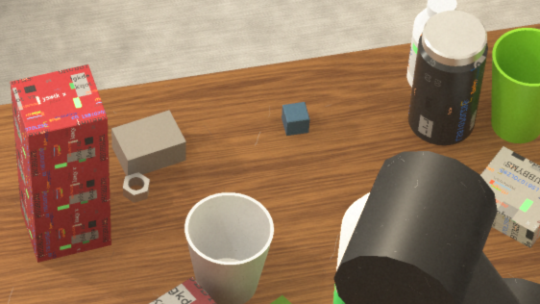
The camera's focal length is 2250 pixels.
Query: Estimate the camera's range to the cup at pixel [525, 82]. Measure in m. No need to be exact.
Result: 2.4 m.
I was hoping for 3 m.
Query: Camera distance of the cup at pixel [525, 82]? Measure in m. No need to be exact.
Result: 2.4 m.
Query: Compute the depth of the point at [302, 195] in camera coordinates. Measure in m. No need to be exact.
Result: 2.3 m.
